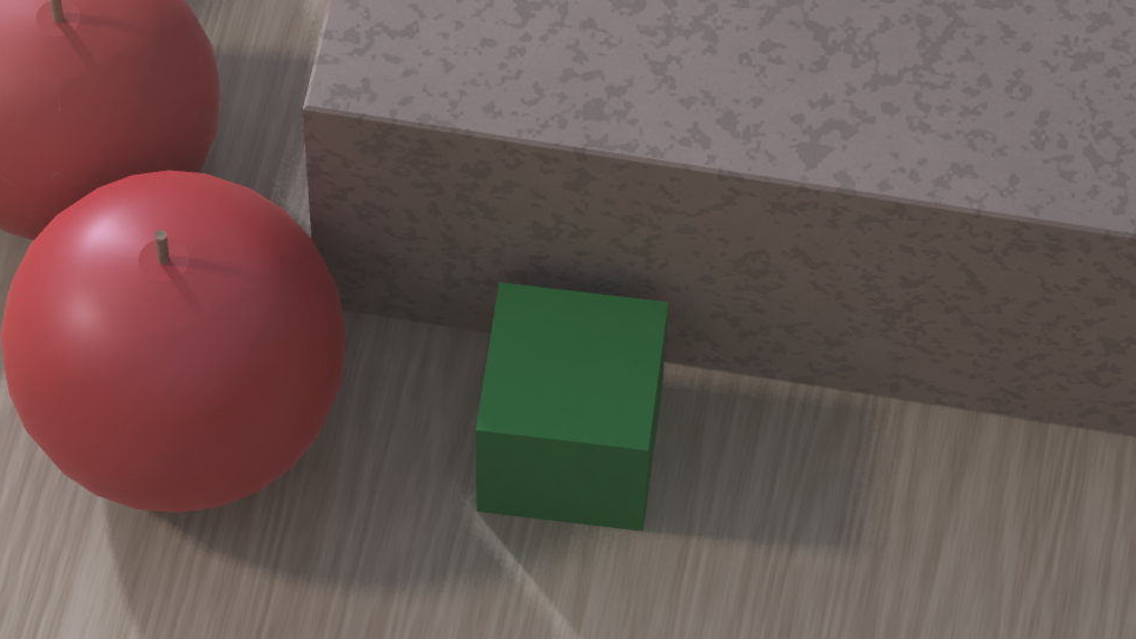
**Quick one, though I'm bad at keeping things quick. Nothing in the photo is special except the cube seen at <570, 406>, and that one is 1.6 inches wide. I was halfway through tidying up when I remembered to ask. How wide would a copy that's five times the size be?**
8 inches

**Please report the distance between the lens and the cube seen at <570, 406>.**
40.3 inches

